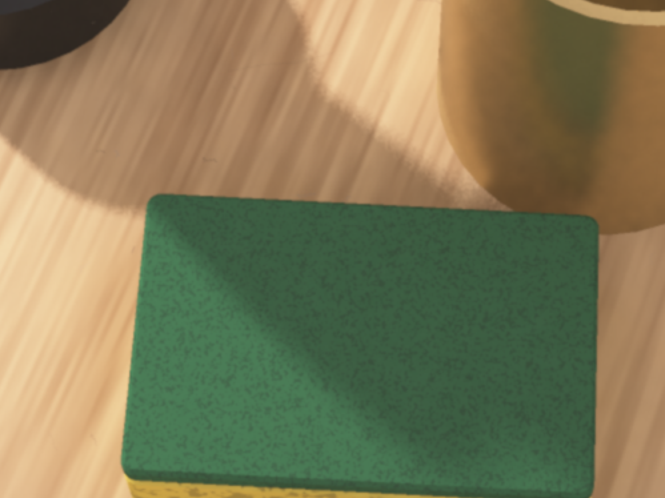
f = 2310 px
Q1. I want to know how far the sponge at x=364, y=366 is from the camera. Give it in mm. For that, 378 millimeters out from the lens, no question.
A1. 378 millimeters

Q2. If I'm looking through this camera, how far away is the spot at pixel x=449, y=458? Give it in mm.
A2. approximately 372 millimeters

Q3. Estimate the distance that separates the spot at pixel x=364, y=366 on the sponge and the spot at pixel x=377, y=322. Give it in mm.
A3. approximately 8 millimeters

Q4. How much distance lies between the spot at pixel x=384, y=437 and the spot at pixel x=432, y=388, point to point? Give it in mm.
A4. approximately 11 millimeters

